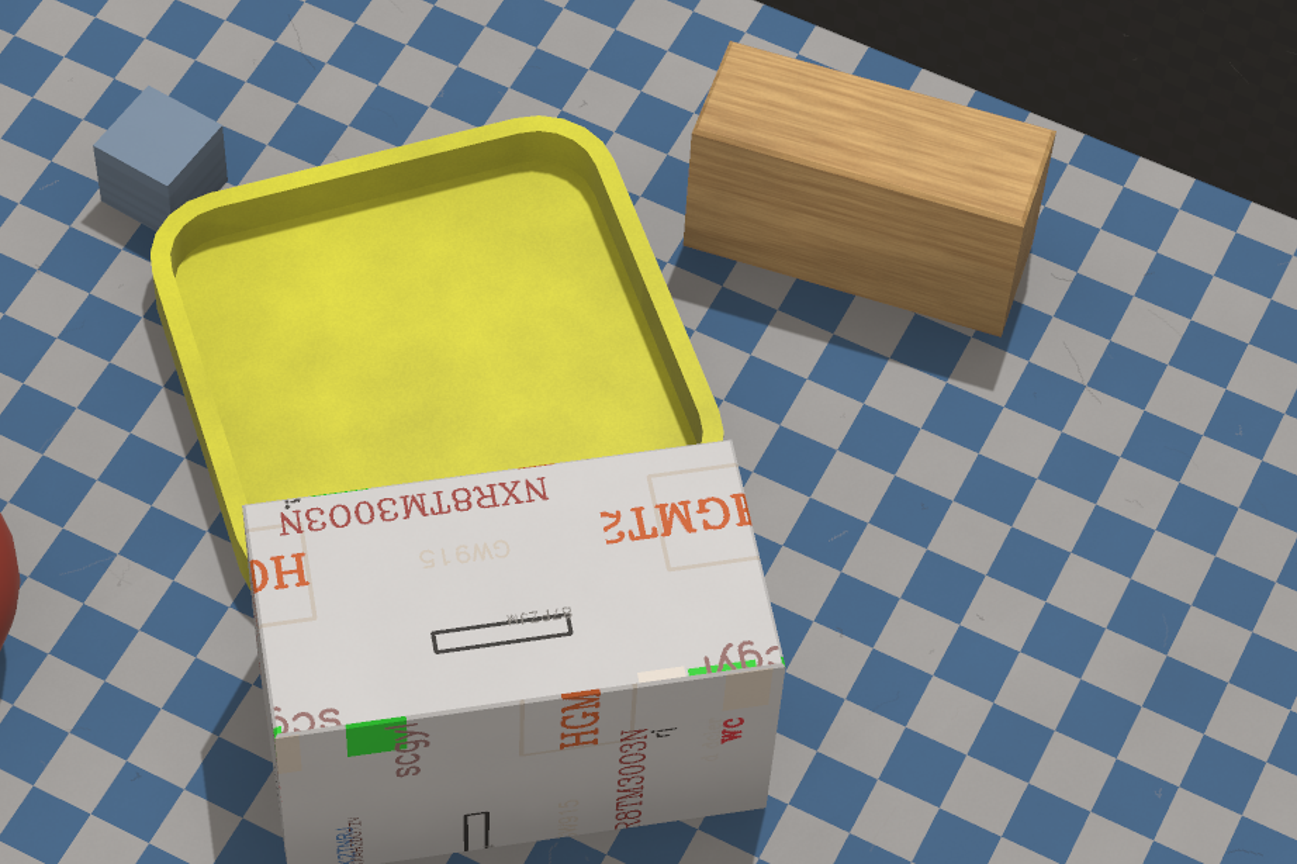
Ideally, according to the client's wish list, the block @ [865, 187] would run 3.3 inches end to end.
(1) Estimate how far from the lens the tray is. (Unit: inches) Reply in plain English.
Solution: Maybe 39.7 inches.
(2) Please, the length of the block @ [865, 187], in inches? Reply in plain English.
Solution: It comes to about 3.8 inches.
